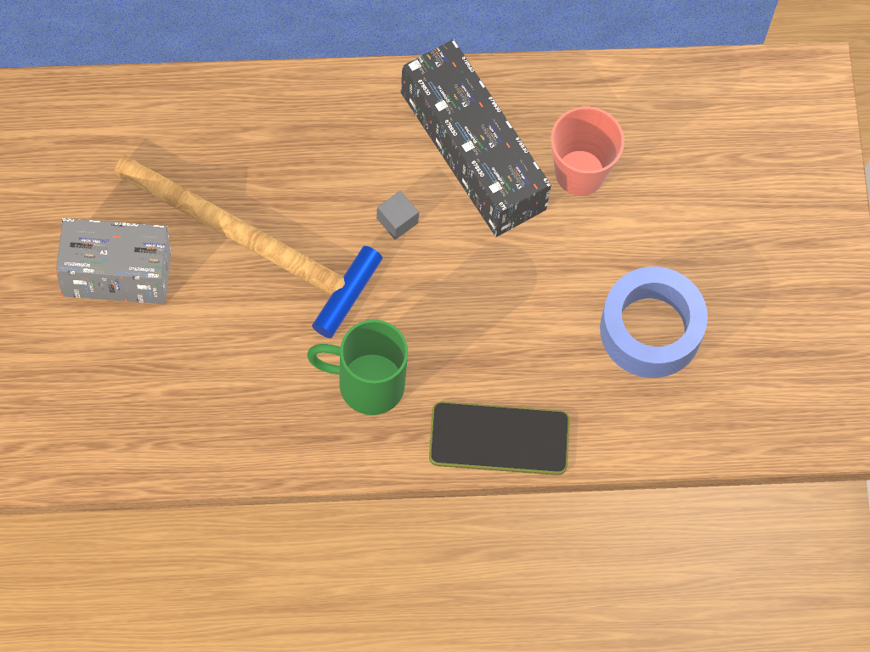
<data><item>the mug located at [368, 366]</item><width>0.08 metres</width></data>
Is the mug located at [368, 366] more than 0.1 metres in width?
No.
